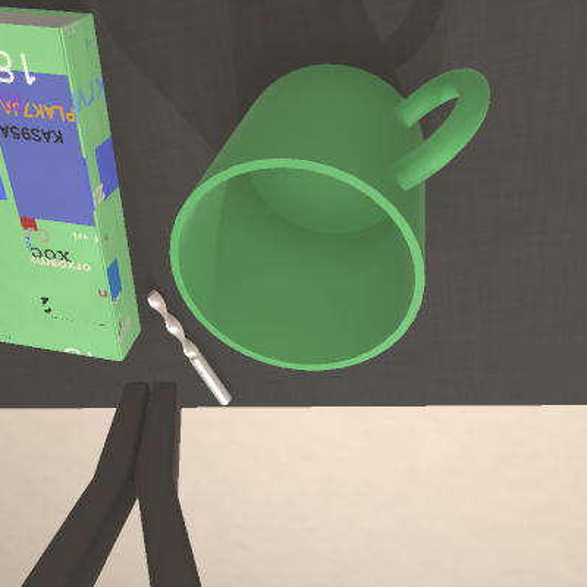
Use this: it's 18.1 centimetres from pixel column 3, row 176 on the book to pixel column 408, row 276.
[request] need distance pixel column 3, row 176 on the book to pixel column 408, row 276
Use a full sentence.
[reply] As the crow flies, pixel column 3, row 176 on the book to pixel column 408, row 276 is 18.1 centimetres.
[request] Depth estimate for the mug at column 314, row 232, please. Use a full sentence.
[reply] The range from the camera to the mug at column 314, row 232 is 26.3 centimetres.
